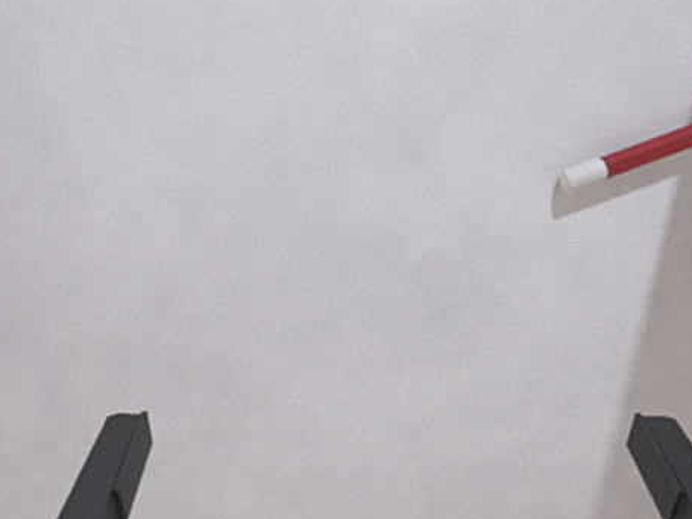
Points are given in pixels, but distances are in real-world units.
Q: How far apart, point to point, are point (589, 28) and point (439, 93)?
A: I'd say 5 centimetres.
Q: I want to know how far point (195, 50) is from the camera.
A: Point (195, 50) sits about 19.6 centimetres away.
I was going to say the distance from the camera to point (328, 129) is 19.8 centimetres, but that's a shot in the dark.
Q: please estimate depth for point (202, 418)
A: Somewhere near 24.1 centimetres.
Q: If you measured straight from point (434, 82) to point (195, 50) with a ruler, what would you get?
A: Just about 7.3 centimetres.
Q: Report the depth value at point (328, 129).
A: Its depth is about 20.9 centimetres.
